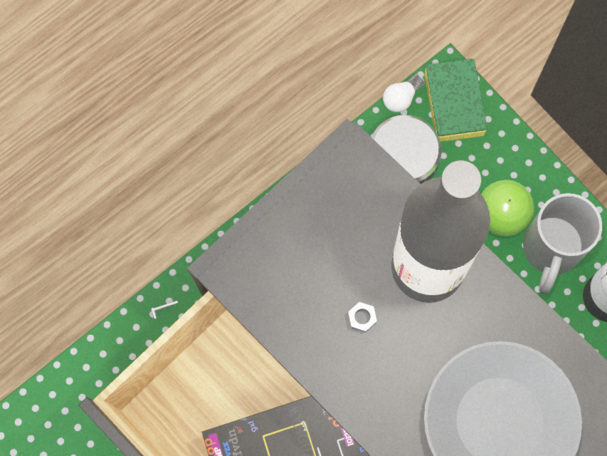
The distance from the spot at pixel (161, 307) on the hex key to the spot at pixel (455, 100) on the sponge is 42.6 centimeters.
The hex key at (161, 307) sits 130.9 centimeters from the camera.
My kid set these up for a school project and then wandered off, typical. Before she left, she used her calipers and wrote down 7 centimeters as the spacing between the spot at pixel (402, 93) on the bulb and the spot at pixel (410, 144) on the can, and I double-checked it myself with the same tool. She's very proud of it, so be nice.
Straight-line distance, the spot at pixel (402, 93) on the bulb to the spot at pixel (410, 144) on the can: 7 centimeters.
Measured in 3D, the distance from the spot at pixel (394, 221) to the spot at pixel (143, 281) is 102.4 centimeters.
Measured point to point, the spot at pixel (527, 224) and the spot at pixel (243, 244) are 36.8 centimeters apart.
